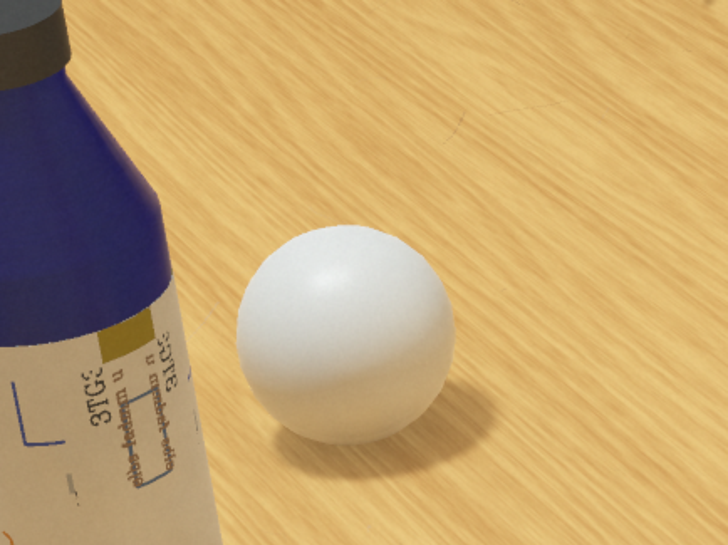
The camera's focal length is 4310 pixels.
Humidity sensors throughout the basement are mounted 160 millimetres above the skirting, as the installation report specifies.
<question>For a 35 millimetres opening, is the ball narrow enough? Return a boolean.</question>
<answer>false</answer>
